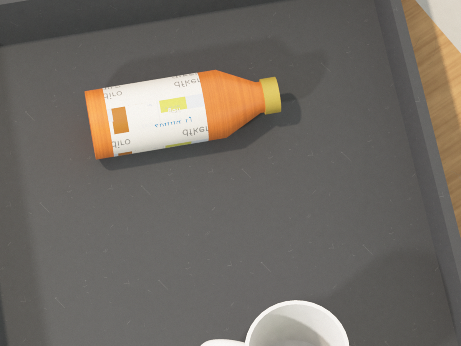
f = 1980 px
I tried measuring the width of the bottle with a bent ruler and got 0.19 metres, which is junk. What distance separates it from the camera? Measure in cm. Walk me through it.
Actual size ≈ 5.7 cm
Edge pixels: (179, 75), (190, 143)
Size in pixels = √((190 − 179)² + (143 − 75)²) = 69 px
Depth = focal length × actual size / size in pixels = 1980 × 5.7 / 69 = 163.6 cm
